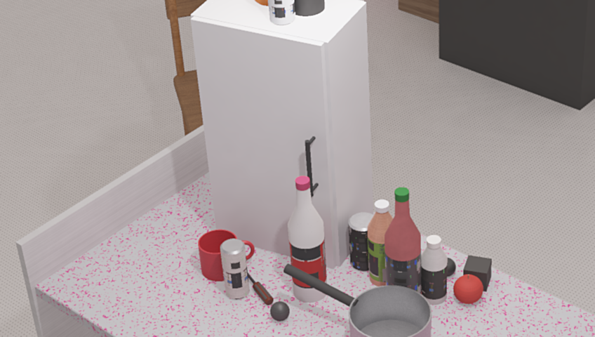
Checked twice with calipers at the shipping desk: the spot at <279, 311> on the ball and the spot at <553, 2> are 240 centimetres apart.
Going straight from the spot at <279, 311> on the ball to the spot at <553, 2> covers 240 centimetres.
